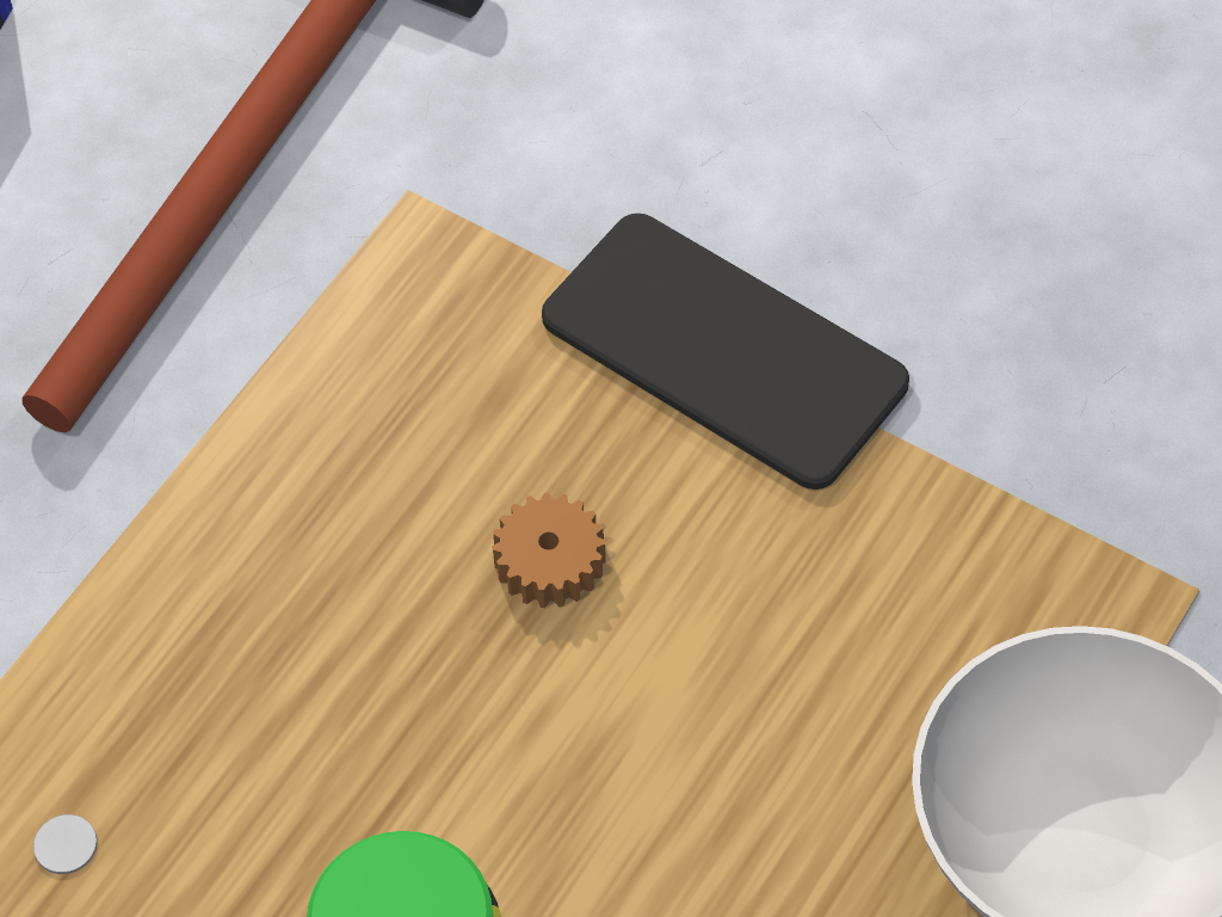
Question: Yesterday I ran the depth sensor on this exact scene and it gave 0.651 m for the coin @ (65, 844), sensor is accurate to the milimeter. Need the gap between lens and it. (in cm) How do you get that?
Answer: Distance ≈ 65.1 cm, as given
So the depth is 65.1 cm.
